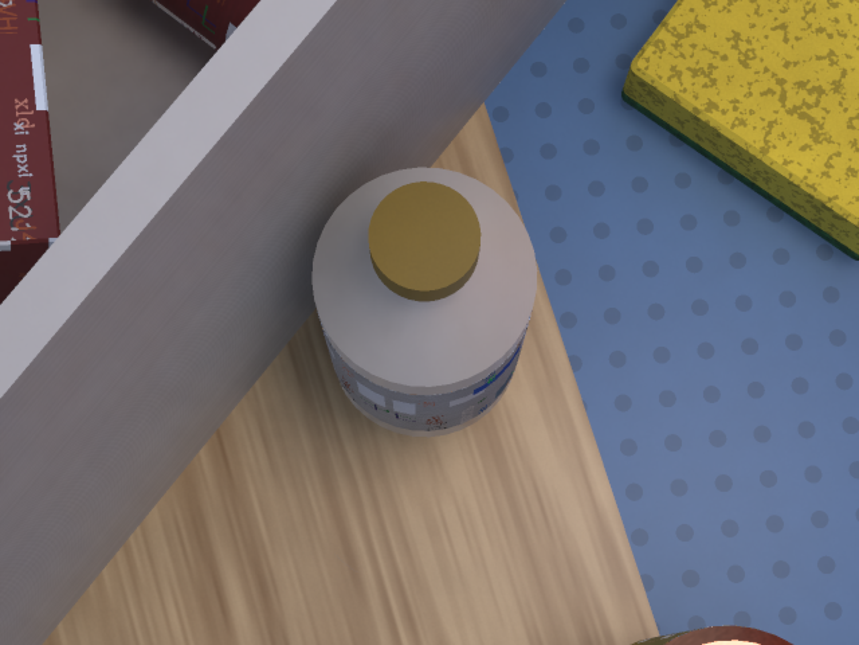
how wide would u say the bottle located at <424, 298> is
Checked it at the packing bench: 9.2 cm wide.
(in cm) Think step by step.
True size = 9.2 cm, as given
Answer: 9.2 cm
